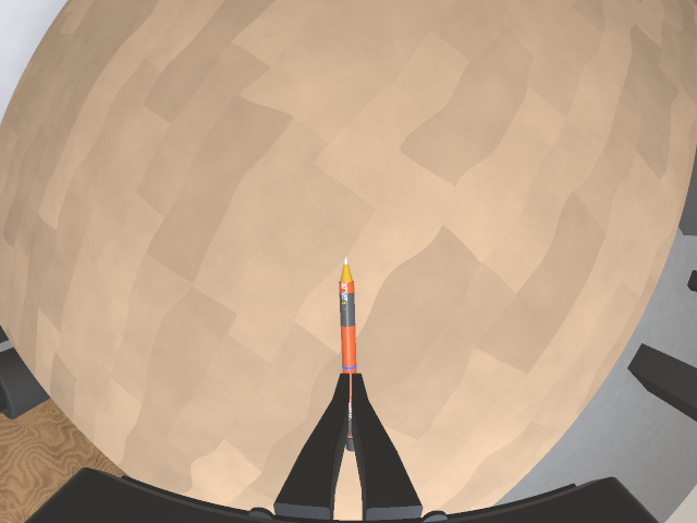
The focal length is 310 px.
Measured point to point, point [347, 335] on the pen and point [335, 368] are 27mm apart.
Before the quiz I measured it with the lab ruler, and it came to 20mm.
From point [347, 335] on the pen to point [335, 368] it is 20mm.
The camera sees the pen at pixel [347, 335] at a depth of 123mm.
